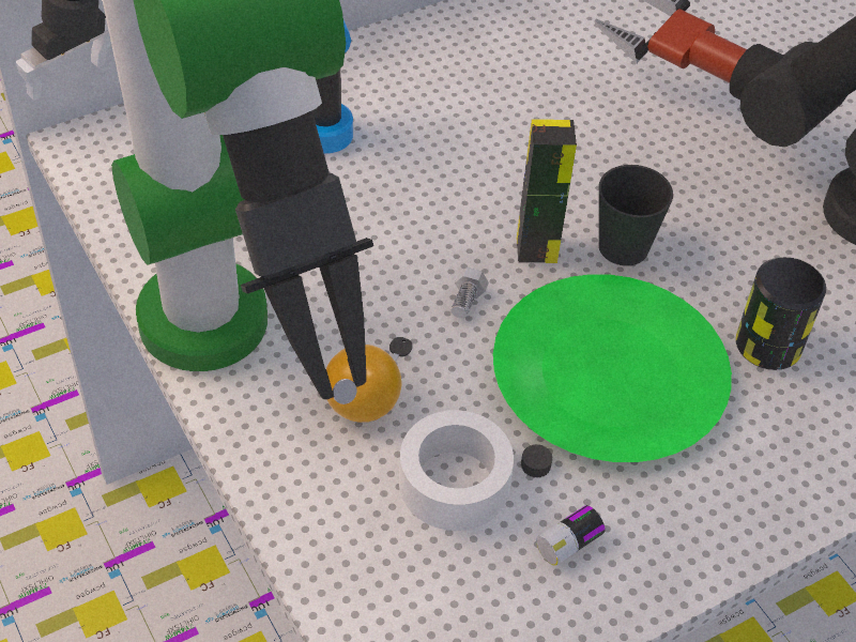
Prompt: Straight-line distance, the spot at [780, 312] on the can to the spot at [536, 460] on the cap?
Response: 30 cm.

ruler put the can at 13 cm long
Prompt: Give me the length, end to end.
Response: 13 cm.

